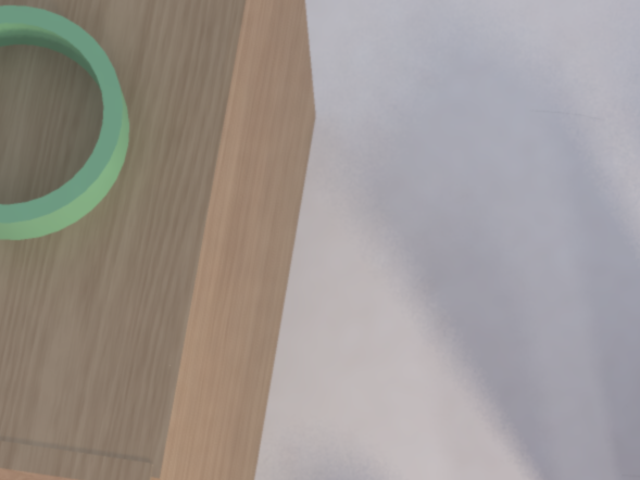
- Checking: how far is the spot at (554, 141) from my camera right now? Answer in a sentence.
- It's roughly 1365 mm from the lens.
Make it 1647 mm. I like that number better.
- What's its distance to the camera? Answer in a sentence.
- The camera is 1365 mm from the spot at (554, 141).
